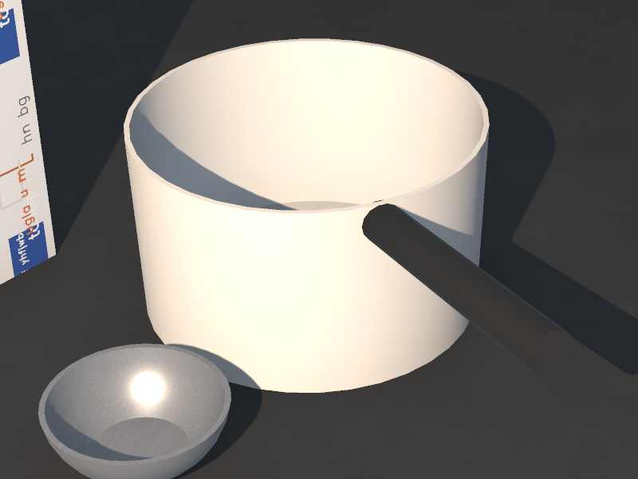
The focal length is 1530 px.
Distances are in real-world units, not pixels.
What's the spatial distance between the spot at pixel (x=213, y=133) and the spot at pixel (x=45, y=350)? About 0.172 meters
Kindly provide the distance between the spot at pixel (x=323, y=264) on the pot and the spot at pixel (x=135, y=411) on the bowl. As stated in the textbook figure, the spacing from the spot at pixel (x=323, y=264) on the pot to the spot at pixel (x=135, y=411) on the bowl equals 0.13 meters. 0.13 meters
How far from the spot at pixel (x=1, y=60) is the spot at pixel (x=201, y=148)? About 0.14 meters
